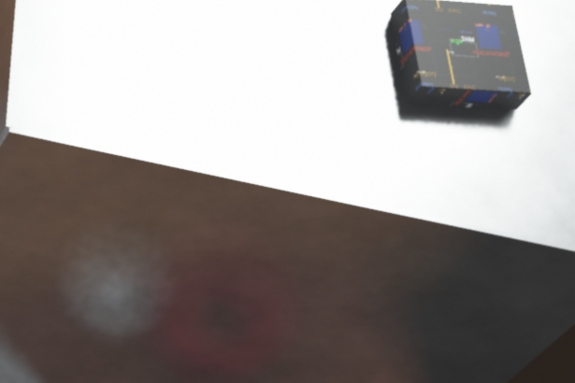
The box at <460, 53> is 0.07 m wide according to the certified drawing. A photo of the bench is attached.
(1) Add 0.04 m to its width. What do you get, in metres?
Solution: 0.11 m
